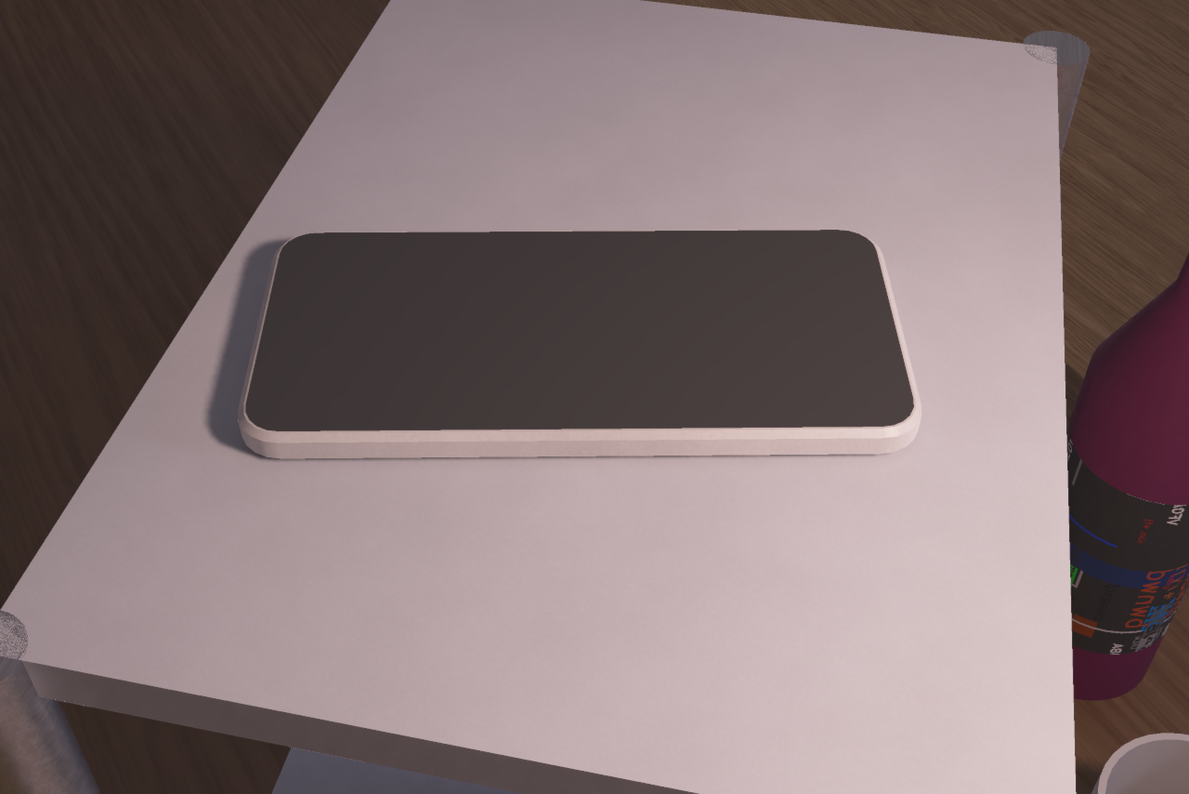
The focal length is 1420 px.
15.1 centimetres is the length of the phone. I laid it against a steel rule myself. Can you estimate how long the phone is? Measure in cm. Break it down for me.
True size ≈ 15.1 cm (as stated)
There's nothing to calculate: the length is 15.1 cm.
